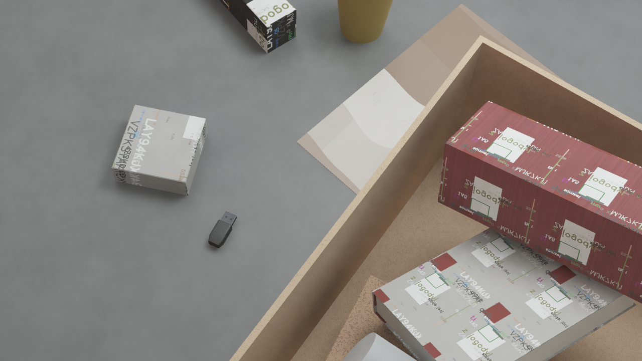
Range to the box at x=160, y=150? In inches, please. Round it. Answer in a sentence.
Relative to the camera, the box at x=160, y=150 sits at a depth of 37 inches.
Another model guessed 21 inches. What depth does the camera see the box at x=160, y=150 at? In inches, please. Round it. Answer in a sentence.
The camera sees the box at x=160, y=150 at a depth of 37 inches.
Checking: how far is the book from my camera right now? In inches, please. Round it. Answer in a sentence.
The depth of the book is 30 inches.
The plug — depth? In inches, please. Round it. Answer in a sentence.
Measured from the camera, the plug is 36 inches away.
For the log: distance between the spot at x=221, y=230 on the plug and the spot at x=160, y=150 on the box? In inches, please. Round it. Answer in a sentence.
The straight-line distance between the spot at x=221, y=230 on the plug and the spot at x=160, y=150 on the box is 4 inches.
